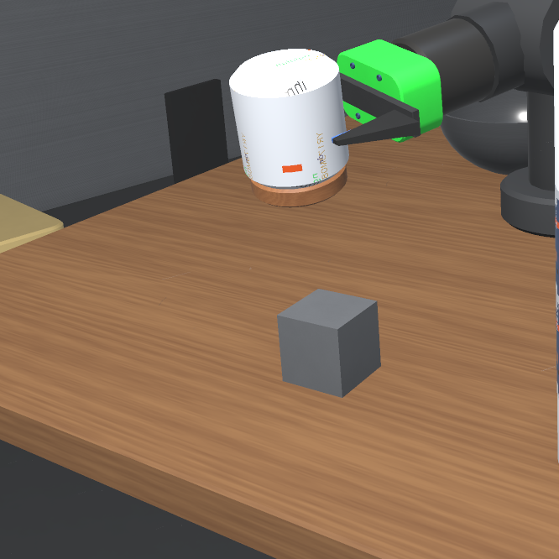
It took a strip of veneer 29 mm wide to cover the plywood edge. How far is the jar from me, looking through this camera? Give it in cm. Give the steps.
Actual size ≈ 7.5 cm
Endpoints: (239, 137), (344, 119)
Size in pixels = sqrt((344 - 239)^2 + (137 - 119)^2) = 107 px
Focal length ≈ 970 px
Depth = focal length * actual size / size in pixels = 970 * 7.5 / 107 = 68.0 cm
